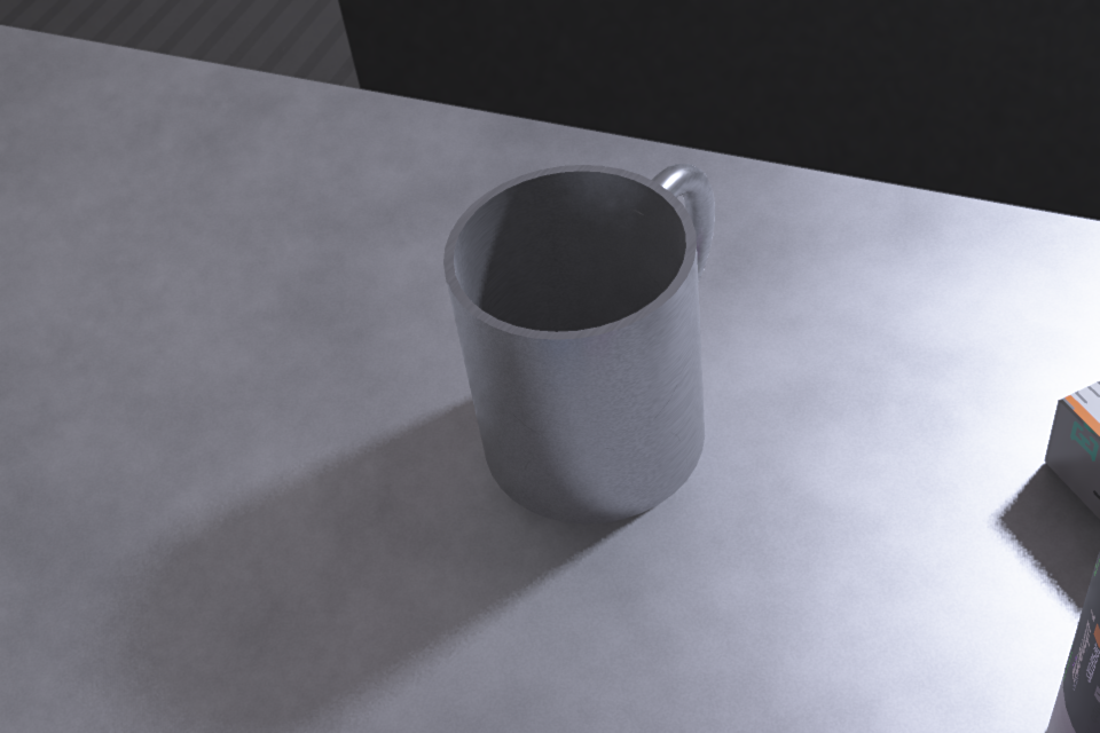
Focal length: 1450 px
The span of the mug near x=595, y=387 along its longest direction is 11.2cm.
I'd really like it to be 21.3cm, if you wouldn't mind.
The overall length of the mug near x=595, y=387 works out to 11.2cm.
